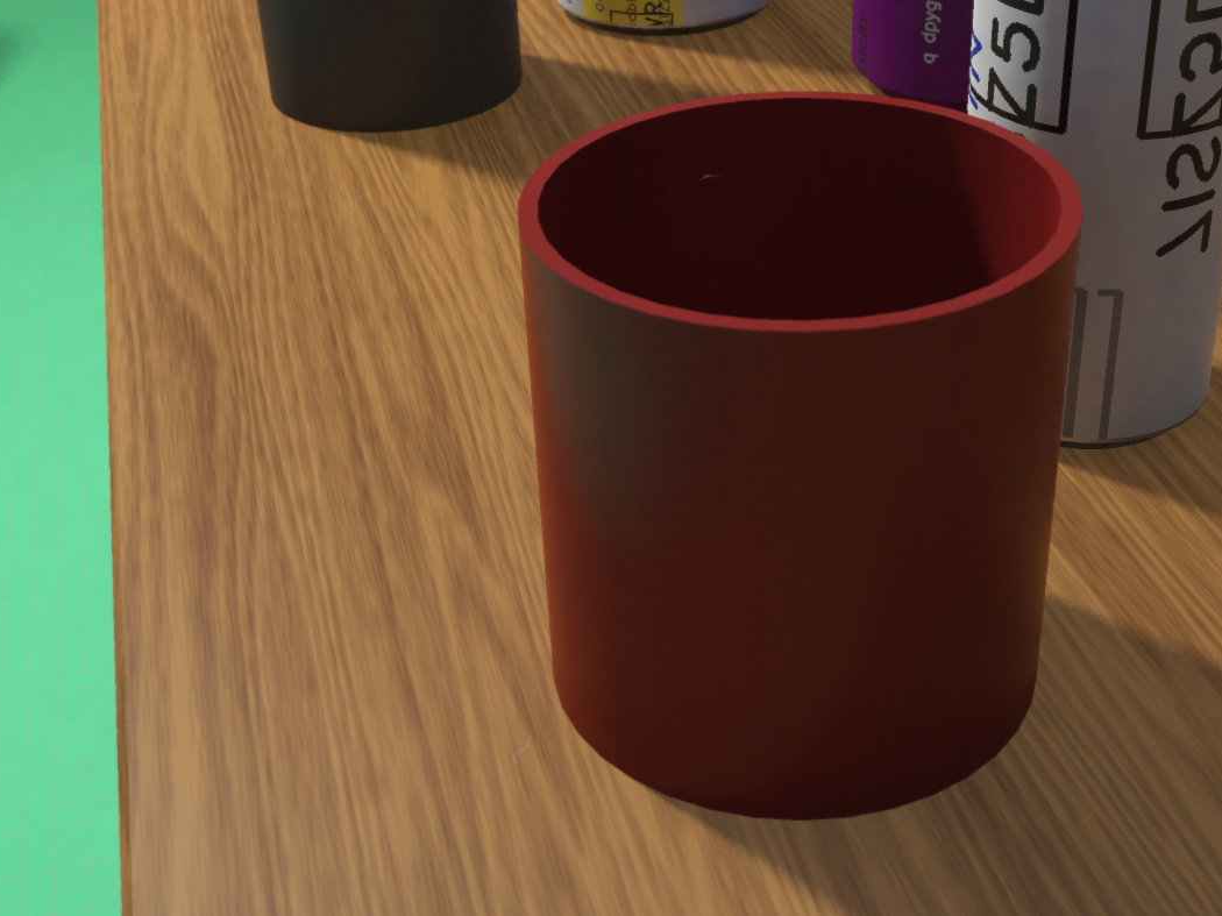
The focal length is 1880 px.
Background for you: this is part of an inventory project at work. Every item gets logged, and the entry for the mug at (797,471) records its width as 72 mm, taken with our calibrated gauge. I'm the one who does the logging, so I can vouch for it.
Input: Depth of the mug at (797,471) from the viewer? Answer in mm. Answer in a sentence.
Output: It's 236 mm away.
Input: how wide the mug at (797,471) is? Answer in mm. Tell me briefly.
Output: 72 mm wide.
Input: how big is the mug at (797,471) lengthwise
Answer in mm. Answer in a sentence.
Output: It's 109 mm long.
